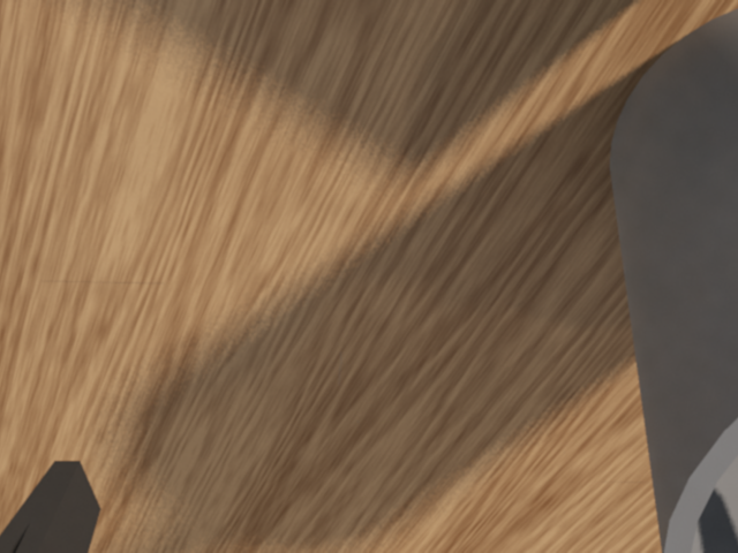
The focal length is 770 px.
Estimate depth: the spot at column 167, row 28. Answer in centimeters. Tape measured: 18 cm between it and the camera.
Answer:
18
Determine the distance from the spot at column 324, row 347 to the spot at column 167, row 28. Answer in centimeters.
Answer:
10.4
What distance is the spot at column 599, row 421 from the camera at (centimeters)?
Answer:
25.1
